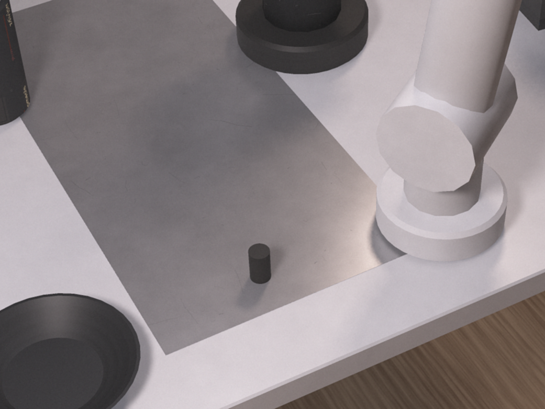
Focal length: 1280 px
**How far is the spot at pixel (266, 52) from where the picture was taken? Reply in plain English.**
51.7 inches or so.

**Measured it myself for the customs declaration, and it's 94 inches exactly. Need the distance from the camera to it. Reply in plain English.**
94 inches.

